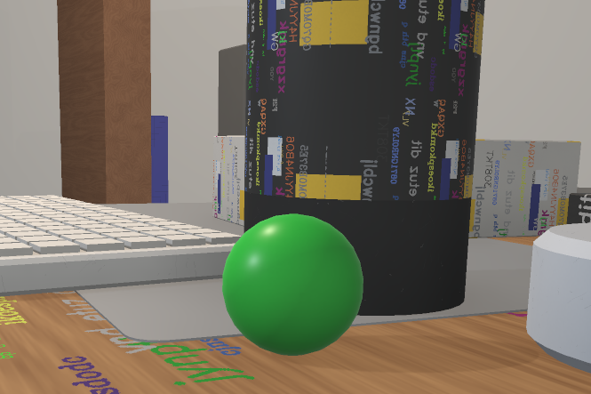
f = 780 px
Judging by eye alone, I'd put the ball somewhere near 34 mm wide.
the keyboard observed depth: 303 mm
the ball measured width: 38 mm
